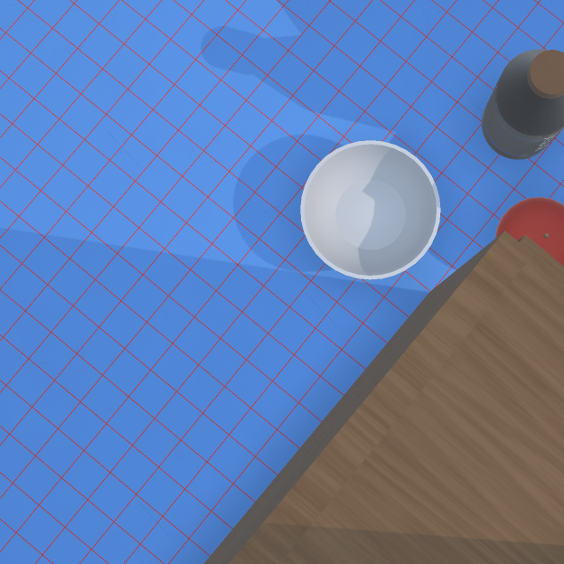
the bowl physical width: 107 mm
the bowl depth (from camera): 858 mm
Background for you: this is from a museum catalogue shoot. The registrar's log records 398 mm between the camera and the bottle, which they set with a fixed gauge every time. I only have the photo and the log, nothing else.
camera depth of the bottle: 398 mm
